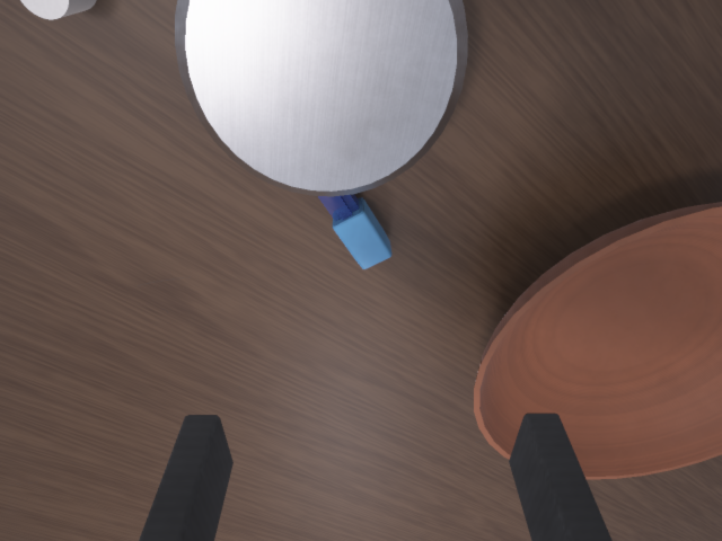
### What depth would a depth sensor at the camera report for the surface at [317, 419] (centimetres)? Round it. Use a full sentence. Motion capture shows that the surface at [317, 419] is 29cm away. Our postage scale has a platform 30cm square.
Relative to the camera, the surface at [317, 419] sits at a depth of 29cm.

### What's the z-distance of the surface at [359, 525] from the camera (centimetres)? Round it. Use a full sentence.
The depth of the surface at [359, 525] is 38cm.

